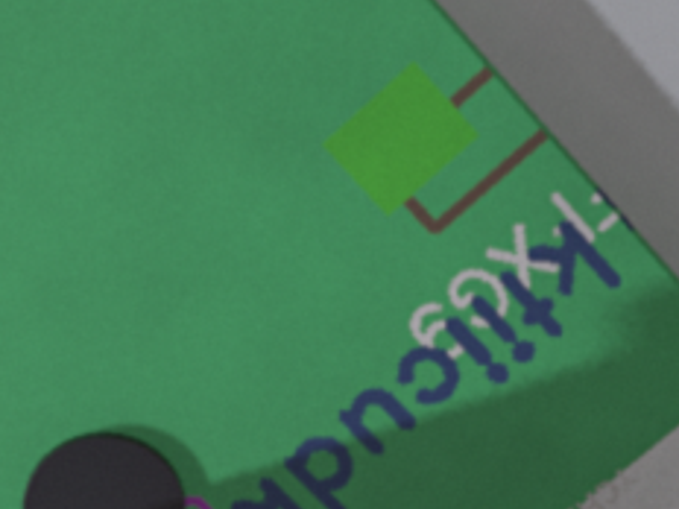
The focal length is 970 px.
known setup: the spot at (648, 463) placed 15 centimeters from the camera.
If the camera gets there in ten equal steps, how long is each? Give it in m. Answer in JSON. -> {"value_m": 0.015}
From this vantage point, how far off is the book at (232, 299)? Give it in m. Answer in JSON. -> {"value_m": 0.132}
